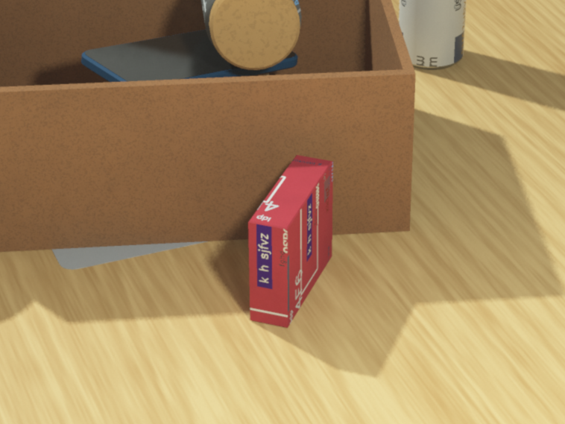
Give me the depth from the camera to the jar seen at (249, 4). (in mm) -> 1172 mm
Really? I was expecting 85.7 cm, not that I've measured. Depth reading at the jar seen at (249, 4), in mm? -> 1172 mm
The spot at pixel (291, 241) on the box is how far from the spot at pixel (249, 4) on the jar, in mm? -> 183 mm
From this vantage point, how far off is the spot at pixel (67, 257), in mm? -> 1178 mm
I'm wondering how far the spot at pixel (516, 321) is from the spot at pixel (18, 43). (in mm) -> 446 mm
